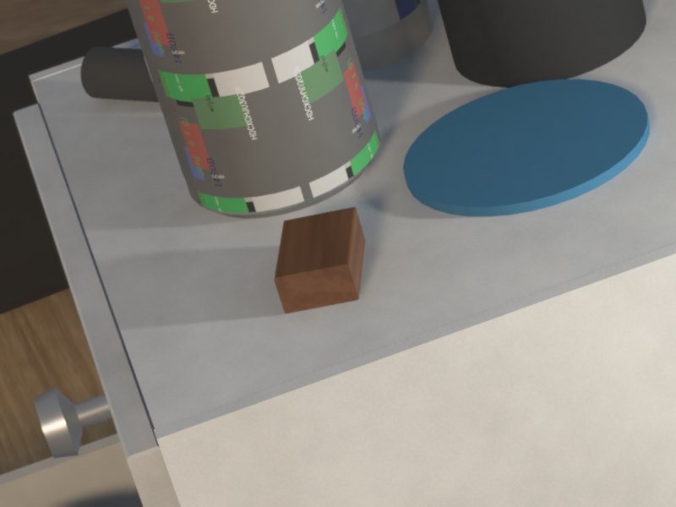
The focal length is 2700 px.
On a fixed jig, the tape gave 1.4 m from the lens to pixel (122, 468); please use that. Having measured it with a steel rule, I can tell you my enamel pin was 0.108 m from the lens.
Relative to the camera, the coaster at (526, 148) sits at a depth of 1.112 m.
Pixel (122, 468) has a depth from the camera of 1.4 m.
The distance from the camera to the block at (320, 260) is 1.051 m.
